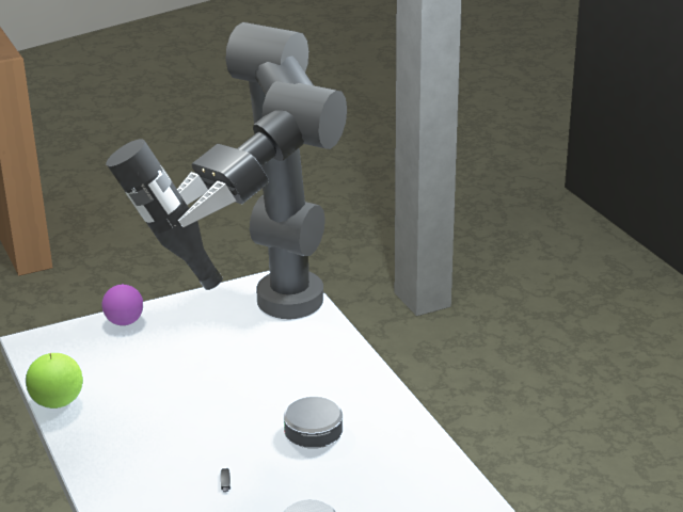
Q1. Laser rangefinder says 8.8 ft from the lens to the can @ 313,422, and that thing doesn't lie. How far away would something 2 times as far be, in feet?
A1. 17.6 ft

